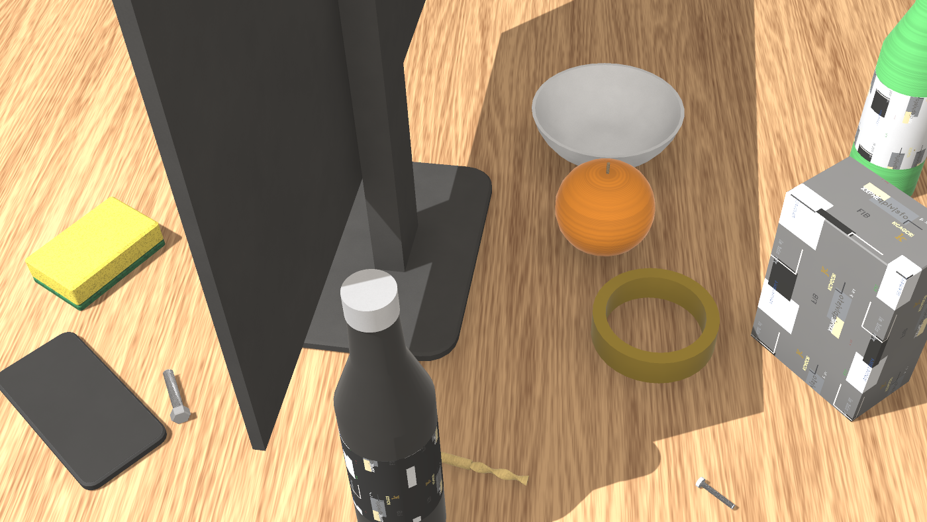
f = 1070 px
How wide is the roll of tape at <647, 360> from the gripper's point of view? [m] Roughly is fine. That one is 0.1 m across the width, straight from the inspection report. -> 0.1
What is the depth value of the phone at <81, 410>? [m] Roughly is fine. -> 0.84
